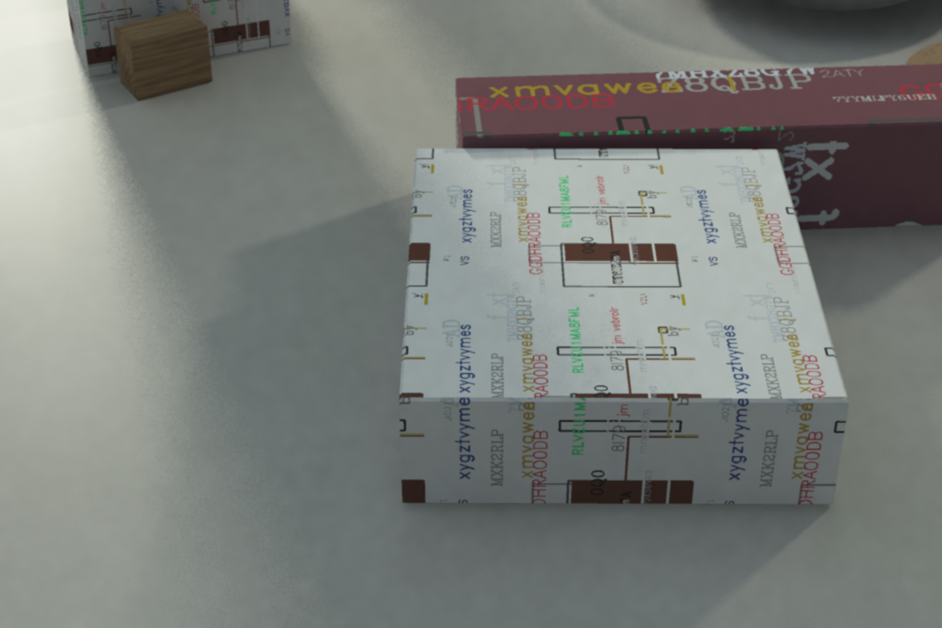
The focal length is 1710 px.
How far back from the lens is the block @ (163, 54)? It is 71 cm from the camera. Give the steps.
Distance from the camera: about 71.0 cm (your figure)
No estimate is needed, so the answer is 71.0 cm.
